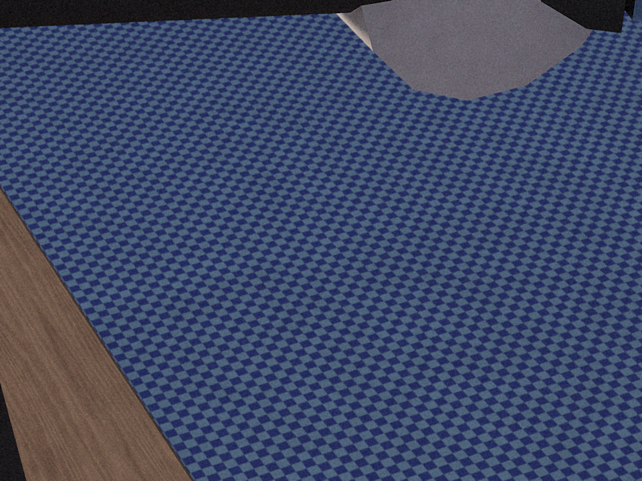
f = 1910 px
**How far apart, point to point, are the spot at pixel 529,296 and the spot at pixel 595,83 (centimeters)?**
57.2 cm

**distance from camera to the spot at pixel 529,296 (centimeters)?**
249.8 cm

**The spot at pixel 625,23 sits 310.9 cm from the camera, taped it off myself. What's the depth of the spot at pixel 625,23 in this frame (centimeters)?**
310.9 cm

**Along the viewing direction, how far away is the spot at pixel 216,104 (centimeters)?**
291.3 cm

